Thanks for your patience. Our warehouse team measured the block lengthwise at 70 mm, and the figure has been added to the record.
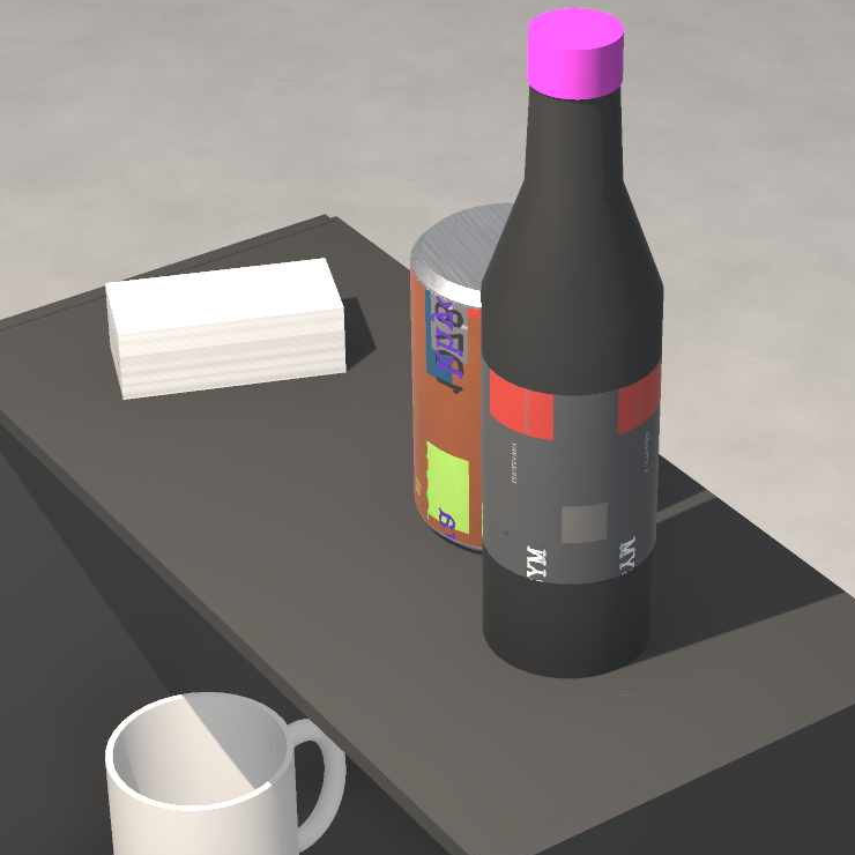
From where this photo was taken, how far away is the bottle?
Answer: 742 mm.
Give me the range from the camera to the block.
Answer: 900 mm.
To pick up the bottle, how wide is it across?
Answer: 45 mm.
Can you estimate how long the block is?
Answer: 70 mm.
